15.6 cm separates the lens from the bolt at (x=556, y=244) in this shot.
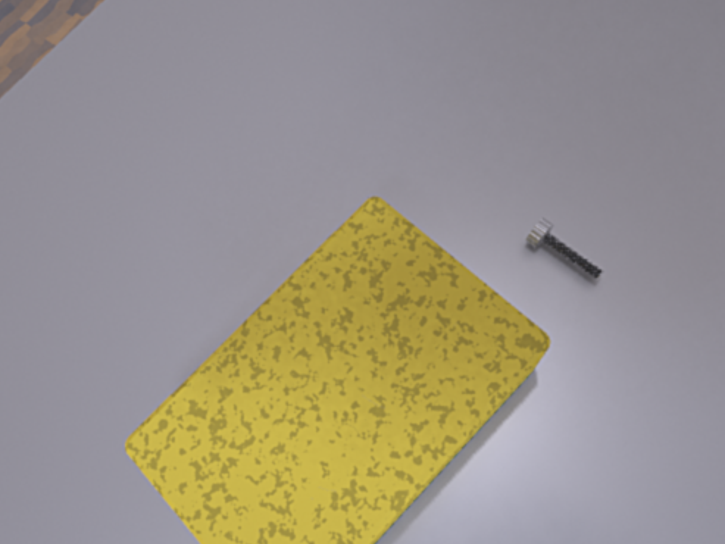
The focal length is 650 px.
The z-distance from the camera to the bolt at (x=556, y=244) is 15.6 cm.
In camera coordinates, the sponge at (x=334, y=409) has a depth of 12.8 cm.
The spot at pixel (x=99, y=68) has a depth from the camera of 19.6 cm.
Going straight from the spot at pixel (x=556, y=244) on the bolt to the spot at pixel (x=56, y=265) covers 13.1 cm.
